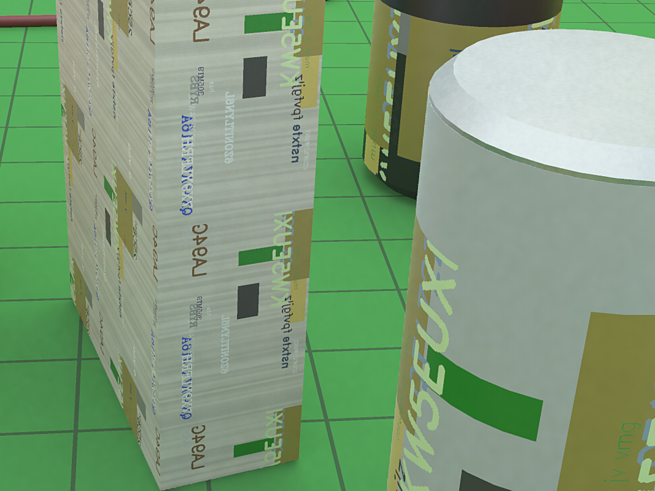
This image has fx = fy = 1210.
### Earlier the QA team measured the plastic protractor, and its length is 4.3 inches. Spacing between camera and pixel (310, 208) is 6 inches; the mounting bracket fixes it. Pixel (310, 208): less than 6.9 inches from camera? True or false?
true

